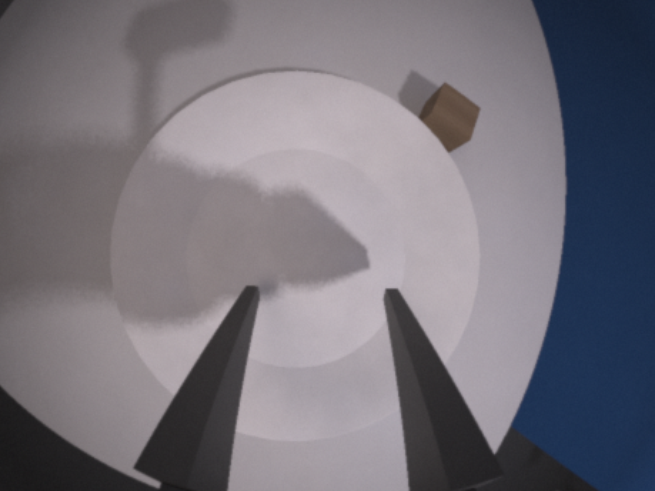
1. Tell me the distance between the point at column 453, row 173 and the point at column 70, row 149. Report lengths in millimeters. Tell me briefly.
About 294 mm, straight-line.
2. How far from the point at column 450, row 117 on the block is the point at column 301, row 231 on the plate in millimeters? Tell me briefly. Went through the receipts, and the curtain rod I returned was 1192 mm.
Close to 119 mm.
